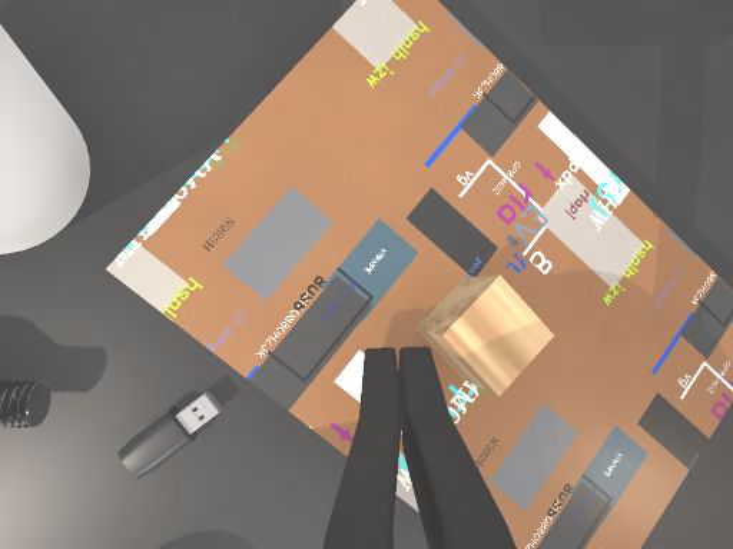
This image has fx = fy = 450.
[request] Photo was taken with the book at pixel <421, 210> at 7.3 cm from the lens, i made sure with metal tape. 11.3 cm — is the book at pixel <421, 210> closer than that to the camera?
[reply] Yes.
